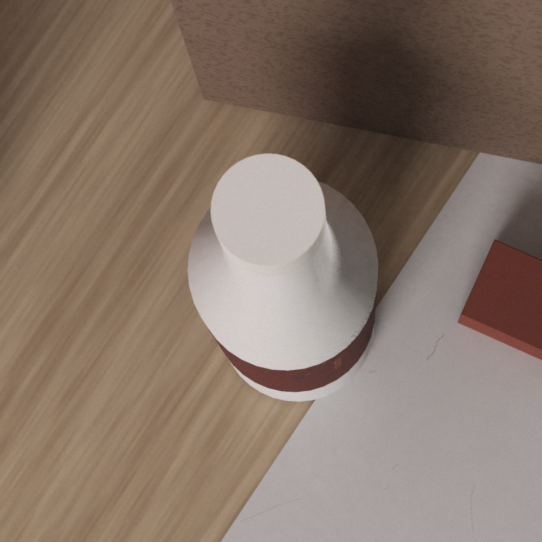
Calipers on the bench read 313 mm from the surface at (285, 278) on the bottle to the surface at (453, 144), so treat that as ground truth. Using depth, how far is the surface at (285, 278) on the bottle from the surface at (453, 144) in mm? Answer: 313 mm
